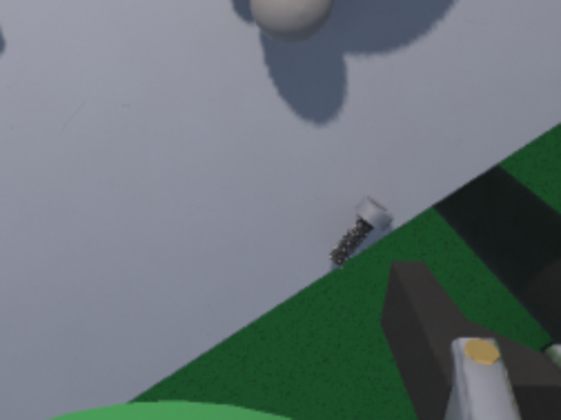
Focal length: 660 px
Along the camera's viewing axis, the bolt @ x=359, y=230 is 42.6 centimetres out.
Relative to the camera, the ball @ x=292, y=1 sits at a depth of 32 centimetres.
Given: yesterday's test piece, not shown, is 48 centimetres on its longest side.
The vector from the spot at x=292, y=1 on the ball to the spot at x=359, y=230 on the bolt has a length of 16.1 centimetres.
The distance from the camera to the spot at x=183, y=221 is 41.3 centimetres.
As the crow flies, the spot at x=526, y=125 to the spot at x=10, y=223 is 32.4 centimetres.
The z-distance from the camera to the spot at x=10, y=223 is 38.8 centimetres.
